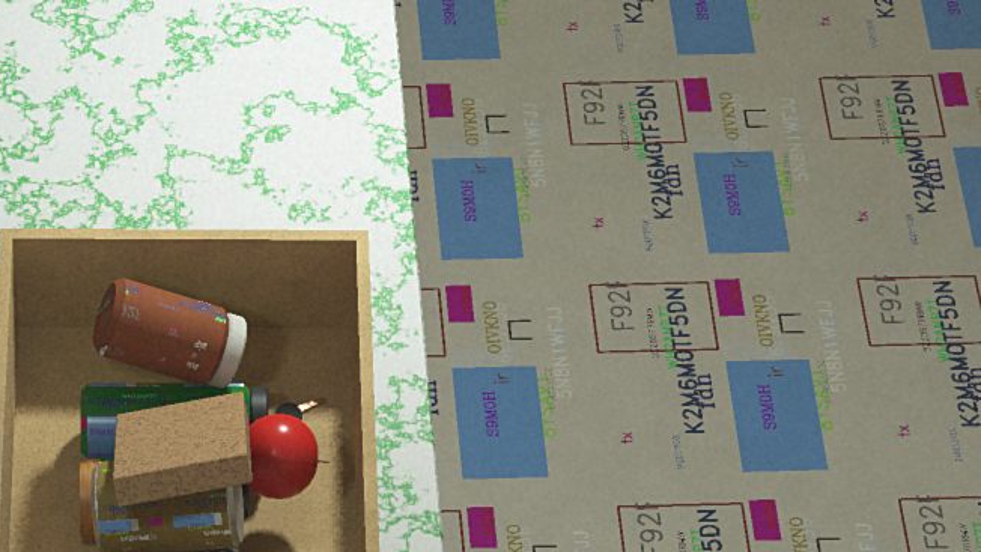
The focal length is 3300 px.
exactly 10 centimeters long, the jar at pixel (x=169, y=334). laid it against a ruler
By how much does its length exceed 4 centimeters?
That would be 6 centimeters.

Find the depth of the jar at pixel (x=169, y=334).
The depth is 220 centimeters.

